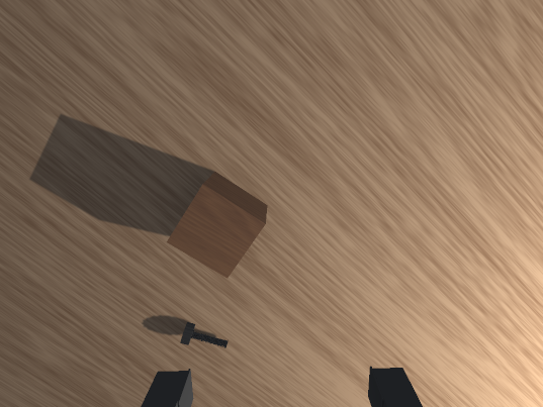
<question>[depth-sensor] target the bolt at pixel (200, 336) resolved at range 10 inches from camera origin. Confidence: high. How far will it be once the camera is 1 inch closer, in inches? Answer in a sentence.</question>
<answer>It works out to 9 inches.</answer>
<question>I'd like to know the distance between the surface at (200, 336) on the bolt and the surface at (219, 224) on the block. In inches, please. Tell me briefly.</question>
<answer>4 inches</answer>
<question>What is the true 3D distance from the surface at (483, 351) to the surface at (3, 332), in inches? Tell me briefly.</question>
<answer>14.3 inches</answer>
